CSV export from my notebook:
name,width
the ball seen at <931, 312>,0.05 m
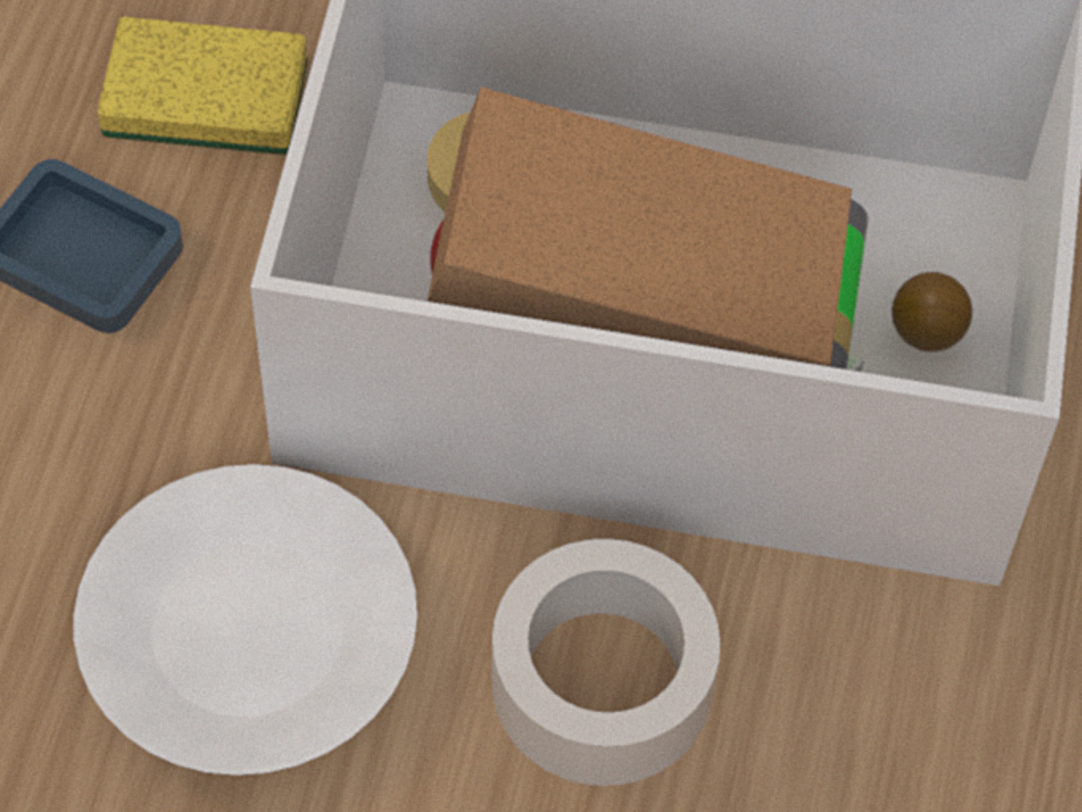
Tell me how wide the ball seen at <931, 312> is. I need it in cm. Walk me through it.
Physical size ≈ 5.0 cm (as stated)
No estimate is needed, so the answer is 5.0 cm.
